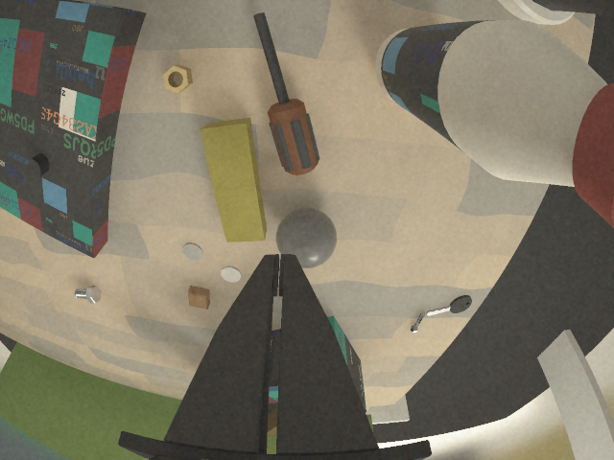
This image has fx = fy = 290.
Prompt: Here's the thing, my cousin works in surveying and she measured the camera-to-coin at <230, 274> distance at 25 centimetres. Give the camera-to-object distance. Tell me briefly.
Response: 25 centimetres, going by the figure you gave.

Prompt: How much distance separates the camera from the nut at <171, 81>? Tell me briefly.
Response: That's 15.1 centimetres.

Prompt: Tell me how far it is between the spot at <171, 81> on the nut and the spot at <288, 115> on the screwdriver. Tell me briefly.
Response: I get 8.1 centimetres.

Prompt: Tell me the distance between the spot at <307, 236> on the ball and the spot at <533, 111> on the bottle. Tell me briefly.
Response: 14.6 centimetres

